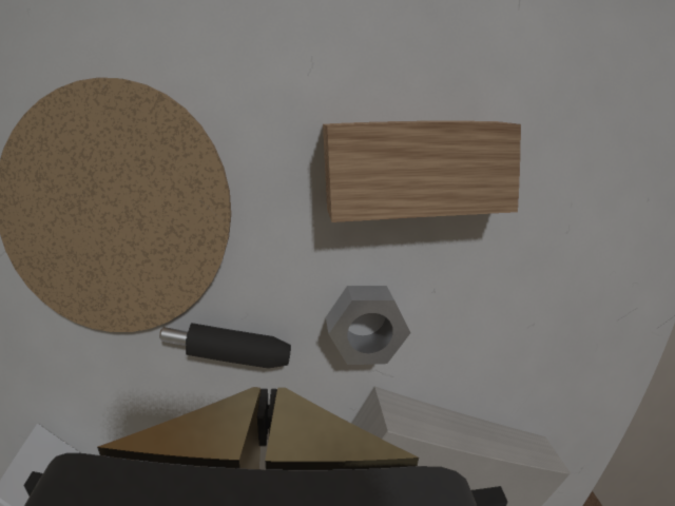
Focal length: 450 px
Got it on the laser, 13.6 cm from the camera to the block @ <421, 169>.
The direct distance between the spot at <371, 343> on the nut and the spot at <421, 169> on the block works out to 6.8 cm.
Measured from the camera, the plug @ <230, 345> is 15.6 cm away.
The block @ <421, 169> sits 13.6 cm from the camera.
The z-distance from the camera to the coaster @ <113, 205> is 14.3 cm.
